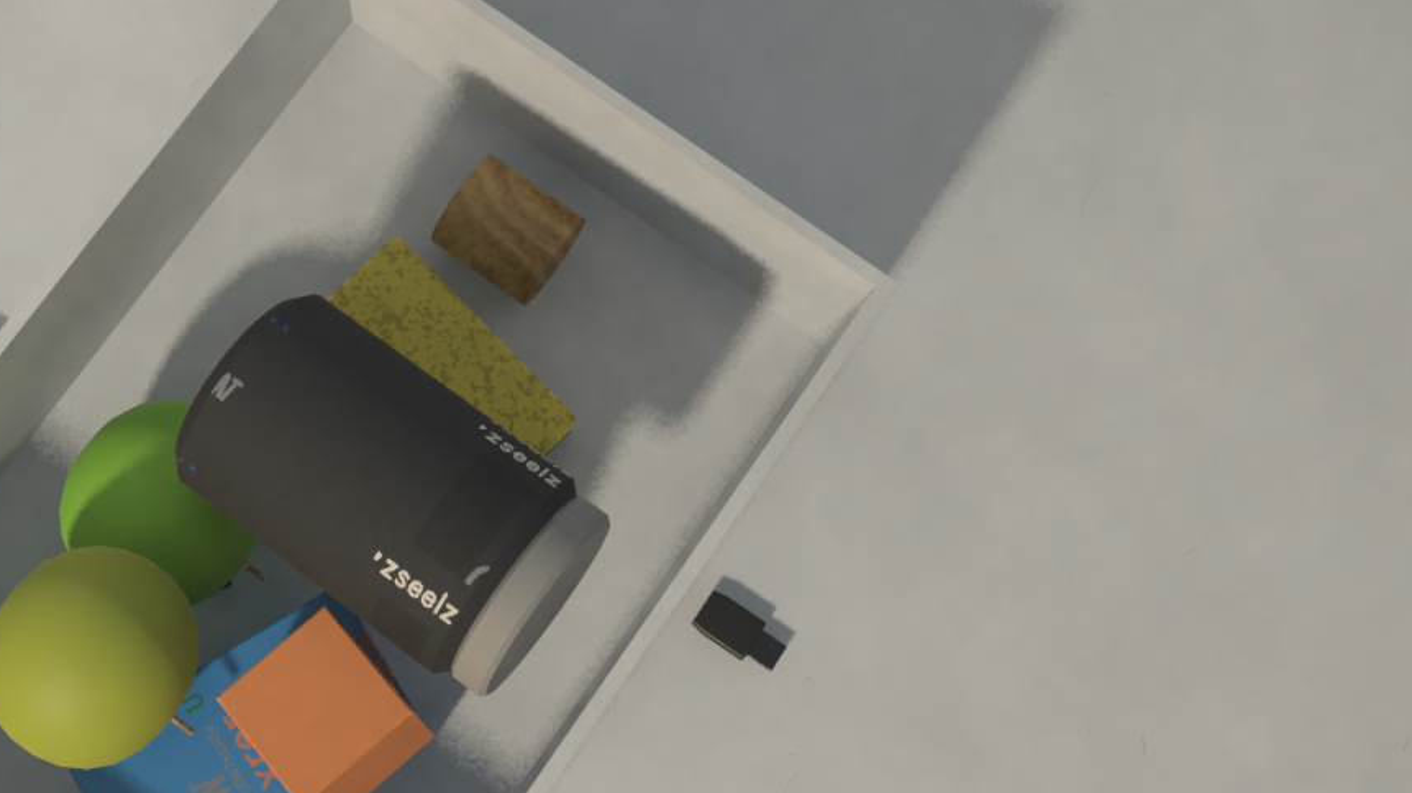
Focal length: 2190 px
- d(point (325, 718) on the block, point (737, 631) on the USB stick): 205 mm.
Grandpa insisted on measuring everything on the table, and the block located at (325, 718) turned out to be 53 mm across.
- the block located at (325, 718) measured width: 53 mm.
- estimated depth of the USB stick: 951 mm.
